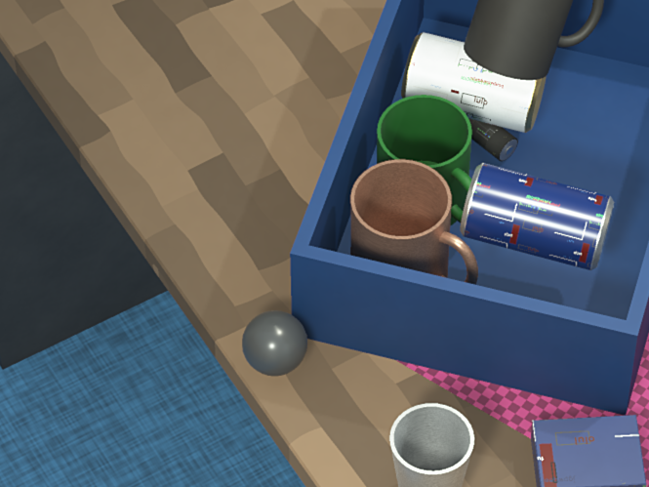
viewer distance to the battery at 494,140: 8.3 feet
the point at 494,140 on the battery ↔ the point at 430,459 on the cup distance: 1.1 feet
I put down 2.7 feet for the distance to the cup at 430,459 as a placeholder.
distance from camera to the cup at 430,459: 7.7 feet
